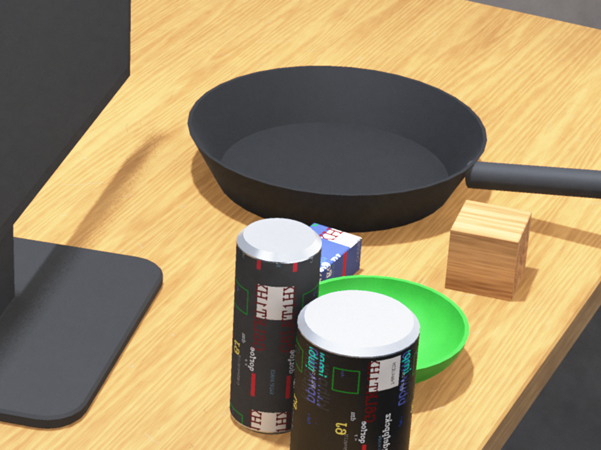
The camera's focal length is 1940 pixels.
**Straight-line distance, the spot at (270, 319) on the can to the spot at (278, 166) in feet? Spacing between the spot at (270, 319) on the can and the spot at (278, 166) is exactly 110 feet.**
That 110 feet doesn't fit this picture. I'd estimate 1.3 feet.

